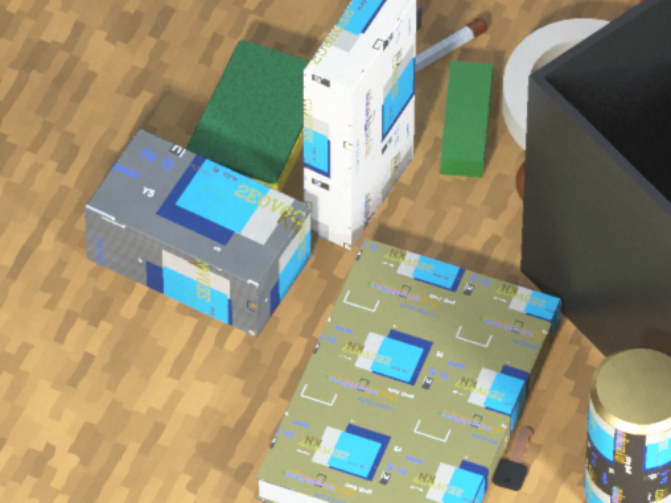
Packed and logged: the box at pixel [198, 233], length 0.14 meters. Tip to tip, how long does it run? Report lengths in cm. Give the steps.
Real size = 14.0 cm (as stated)
So the length is 14.0 cm.
